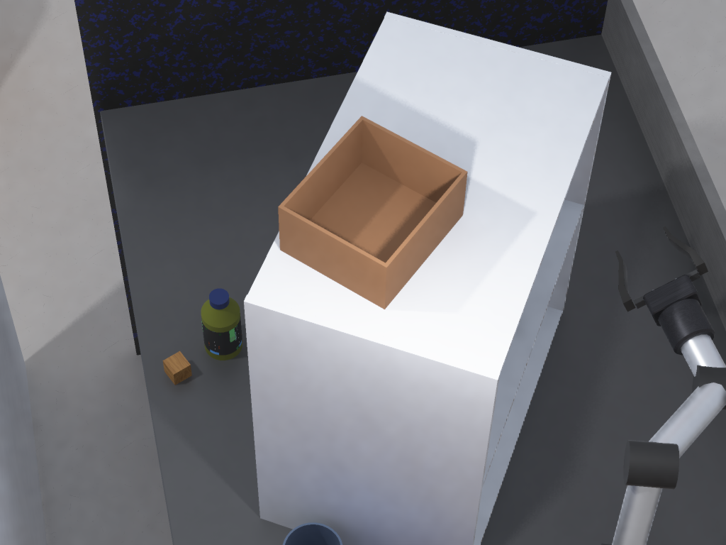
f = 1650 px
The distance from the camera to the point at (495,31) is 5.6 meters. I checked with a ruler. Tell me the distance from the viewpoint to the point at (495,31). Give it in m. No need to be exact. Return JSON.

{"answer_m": 5.6}

